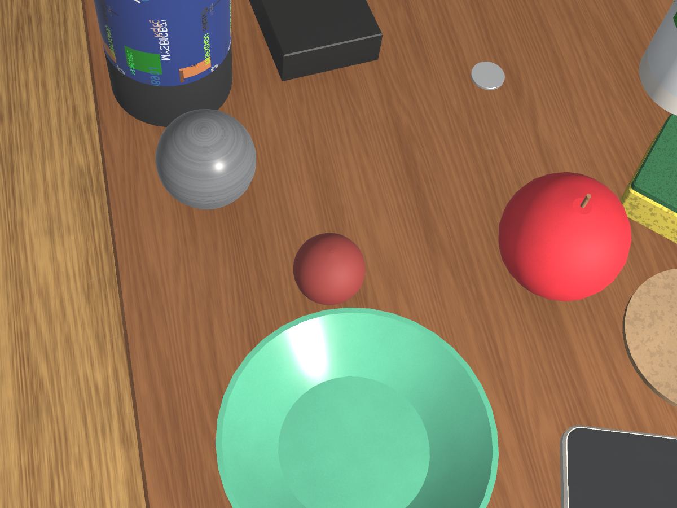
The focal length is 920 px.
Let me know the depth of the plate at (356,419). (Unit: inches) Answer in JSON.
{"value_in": 19.1}

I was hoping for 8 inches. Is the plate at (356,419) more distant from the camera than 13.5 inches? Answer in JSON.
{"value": true}

